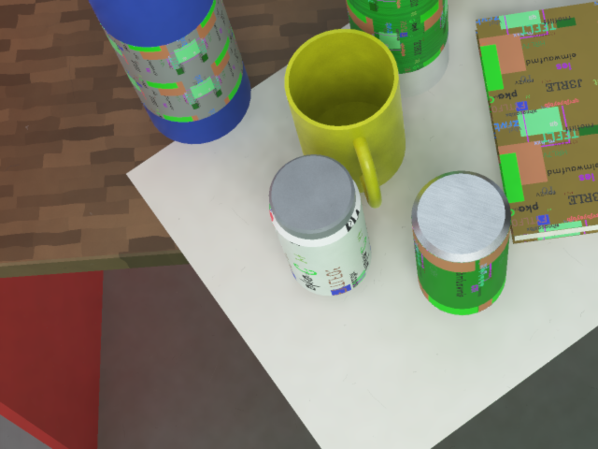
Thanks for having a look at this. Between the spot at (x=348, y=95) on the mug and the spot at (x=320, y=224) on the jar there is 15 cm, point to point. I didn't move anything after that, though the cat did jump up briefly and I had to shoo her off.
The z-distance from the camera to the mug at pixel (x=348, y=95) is 75 cm.
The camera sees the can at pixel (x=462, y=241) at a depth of 62 cm.
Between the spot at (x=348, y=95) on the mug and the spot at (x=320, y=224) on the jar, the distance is 15 cm.
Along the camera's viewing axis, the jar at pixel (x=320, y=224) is 63 cm out.
